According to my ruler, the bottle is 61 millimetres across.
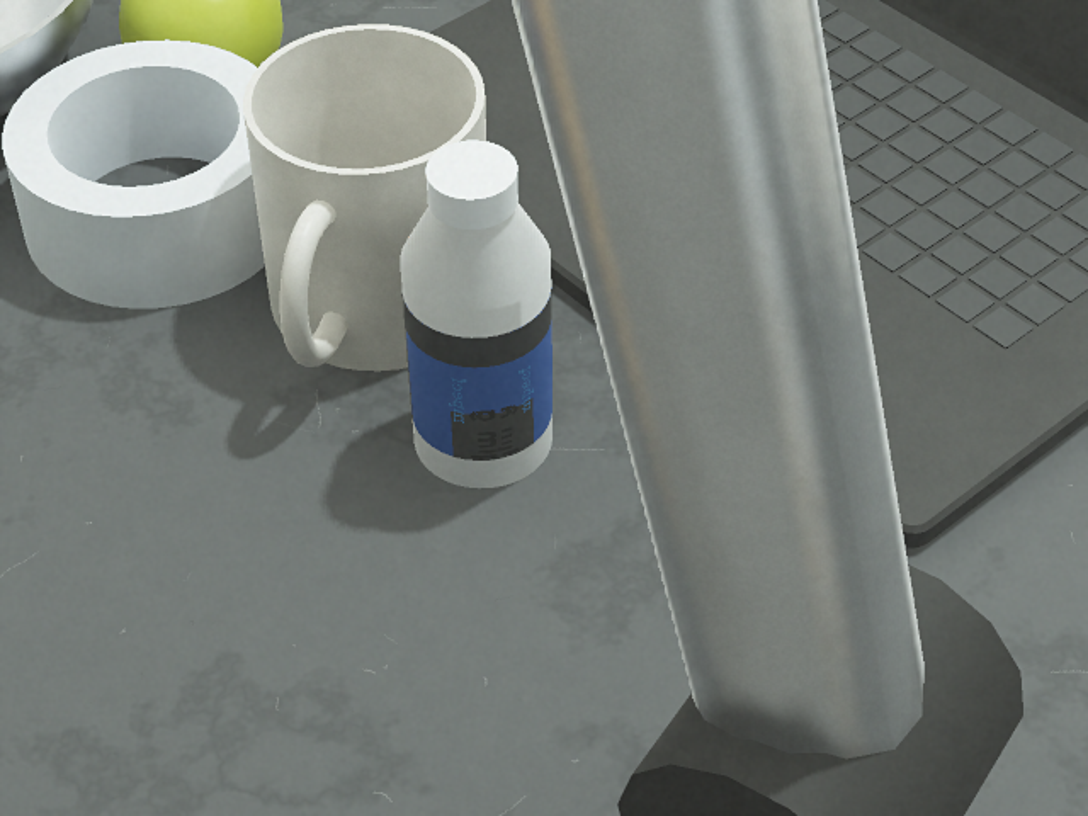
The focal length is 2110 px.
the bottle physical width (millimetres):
61
